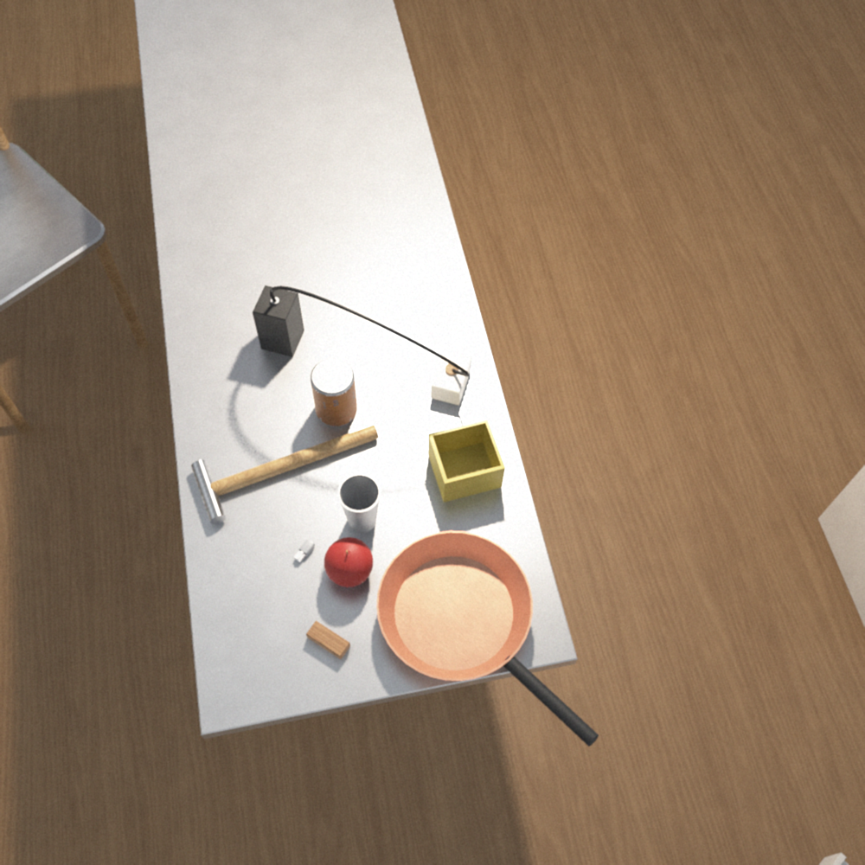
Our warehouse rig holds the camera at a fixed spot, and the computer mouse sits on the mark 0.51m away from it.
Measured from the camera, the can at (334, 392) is 1.62m away.
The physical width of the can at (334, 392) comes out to 0.07m.
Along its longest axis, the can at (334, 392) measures 0.12m.
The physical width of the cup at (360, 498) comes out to 0.06m.
